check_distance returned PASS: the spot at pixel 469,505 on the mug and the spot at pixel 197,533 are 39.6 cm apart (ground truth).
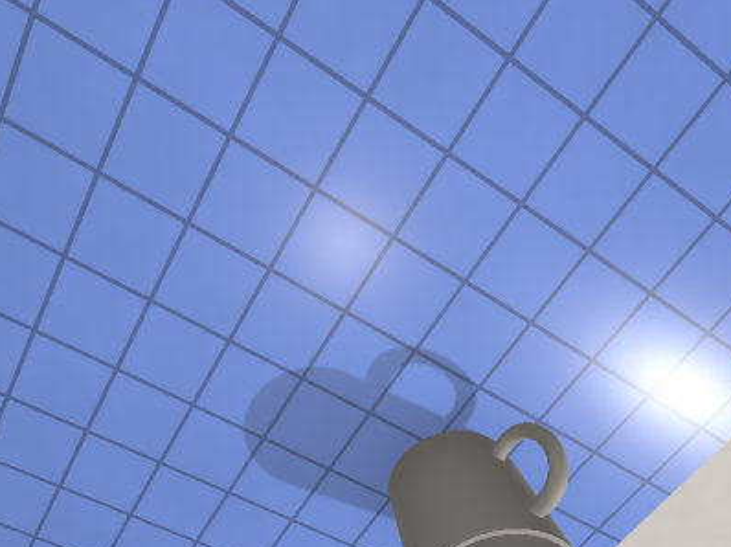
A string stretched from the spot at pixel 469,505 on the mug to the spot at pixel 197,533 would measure 39.6 cm.
